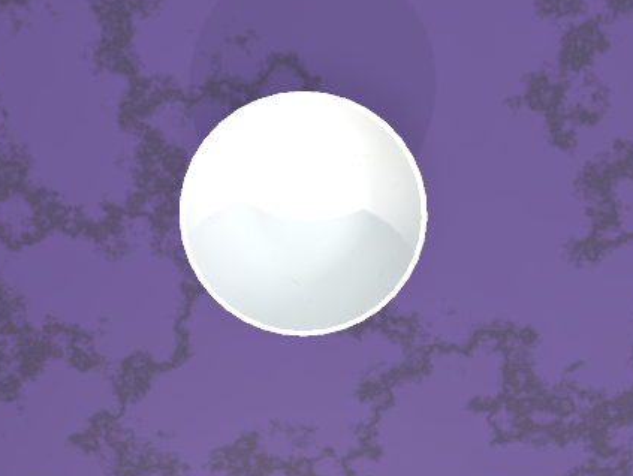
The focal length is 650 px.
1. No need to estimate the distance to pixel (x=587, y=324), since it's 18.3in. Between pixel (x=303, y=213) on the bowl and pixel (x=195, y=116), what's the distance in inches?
About 3.7in.
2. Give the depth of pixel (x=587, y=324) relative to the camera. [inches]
18.3in.
